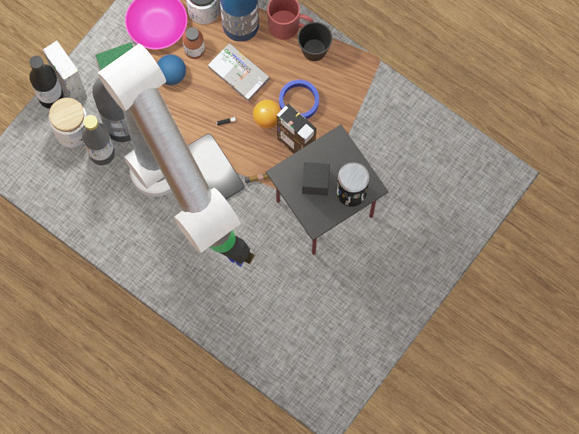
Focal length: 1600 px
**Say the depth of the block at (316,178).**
11.3 ft

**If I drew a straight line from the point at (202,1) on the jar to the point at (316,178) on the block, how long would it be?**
1.8 ft

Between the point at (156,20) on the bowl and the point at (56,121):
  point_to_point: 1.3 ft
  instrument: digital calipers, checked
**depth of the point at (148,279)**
12.5 ft

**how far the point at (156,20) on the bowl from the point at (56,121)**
1.3 ft

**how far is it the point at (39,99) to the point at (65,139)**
0.4 ft

